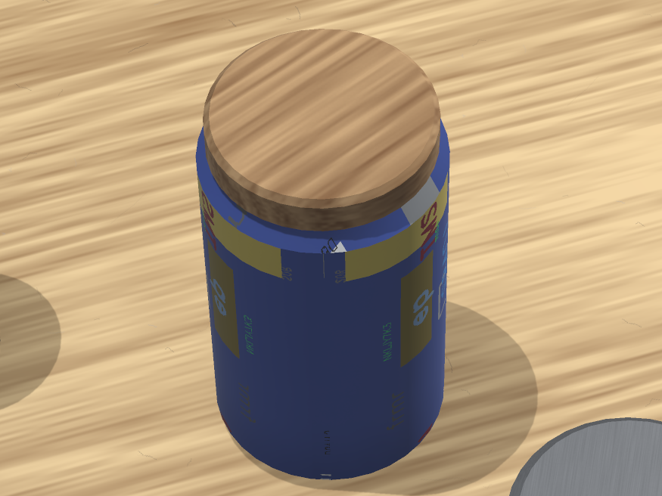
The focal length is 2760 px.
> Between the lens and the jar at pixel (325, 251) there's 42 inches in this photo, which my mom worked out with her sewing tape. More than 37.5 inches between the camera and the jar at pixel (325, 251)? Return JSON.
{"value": true}
